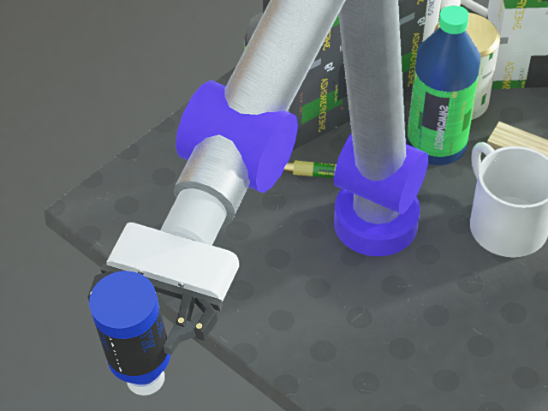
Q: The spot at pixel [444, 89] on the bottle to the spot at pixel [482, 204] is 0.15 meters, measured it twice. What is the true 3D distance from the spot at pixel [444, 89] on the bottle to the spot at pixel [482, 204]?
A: 0.15 meters.
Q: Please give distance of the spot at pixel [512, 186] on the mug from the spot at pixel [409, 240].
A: 0.16 meters.
